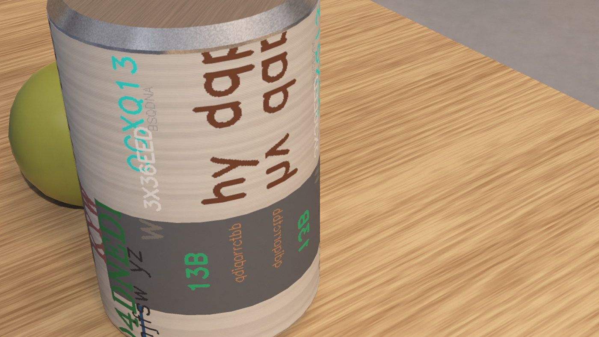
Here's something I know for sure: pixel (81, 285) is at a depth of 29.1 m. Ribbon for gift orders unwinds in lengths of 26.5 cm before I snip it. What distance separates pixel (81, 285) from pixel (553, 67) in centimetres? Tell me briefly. About 173.5 cm.
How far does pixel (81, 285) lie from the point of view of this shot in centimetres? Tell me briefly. I think there's been a mix-up: it looks like 29.1 cm, not 29.1 m.
